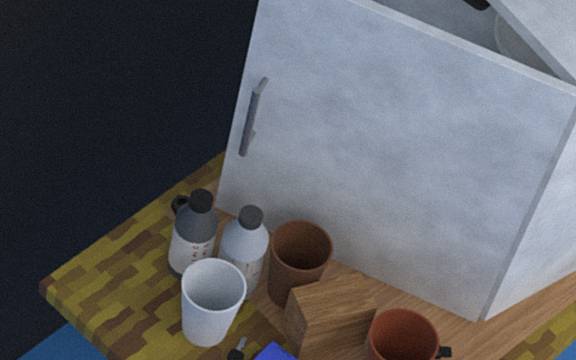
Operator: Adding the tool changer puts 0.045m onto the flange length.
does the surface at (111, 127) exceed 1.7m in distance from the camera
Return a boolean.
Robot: true
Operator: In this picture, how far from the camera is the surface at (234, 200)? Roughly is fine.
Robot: 2.4m
